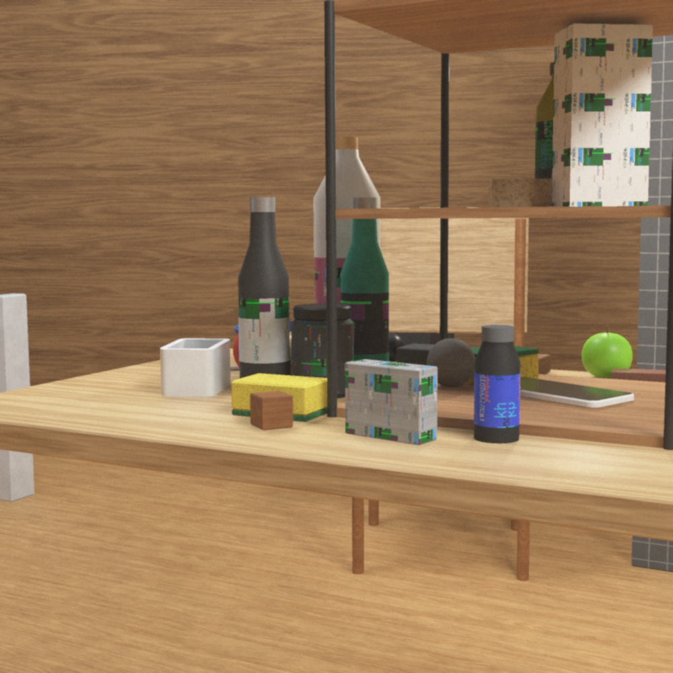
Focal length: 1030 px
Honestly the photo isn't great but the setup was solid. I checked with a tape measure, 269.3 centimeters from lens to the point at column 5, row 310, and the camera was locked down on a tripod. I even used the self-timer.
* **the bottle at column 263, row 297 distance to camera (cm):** 107.3
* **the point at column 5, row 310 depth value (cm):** 269.3
